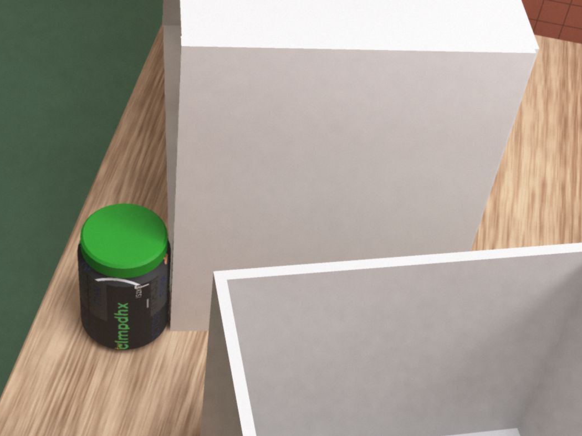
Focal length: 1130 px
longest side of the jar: 119 mm
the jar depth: 841 mm
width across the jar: 69 mm
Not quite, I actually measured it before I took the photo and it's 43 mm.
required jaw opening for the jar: 43 mm
